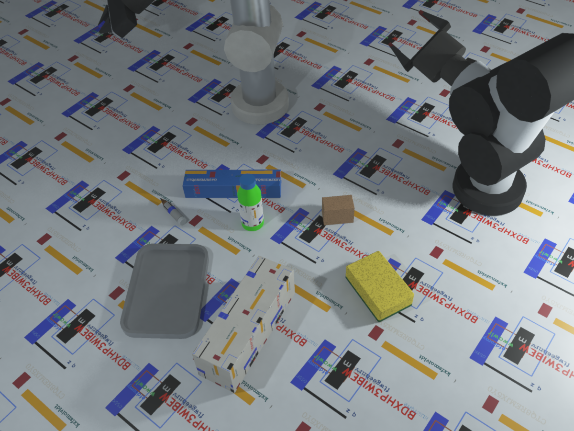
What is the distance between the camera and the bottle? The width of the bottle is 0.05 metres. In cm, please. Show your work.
Real size ≈ 5.0 cm (as stated)
Edge pixels: (238, 203), (261, 201)
Size in pixels = √((261 − 238)² + (203 − 201)²) = 23 px
Focal length ≈ 610 px
Depth = focal length × real size / size in pixels = 610 × 5.0 / 23 = 132.6 cm
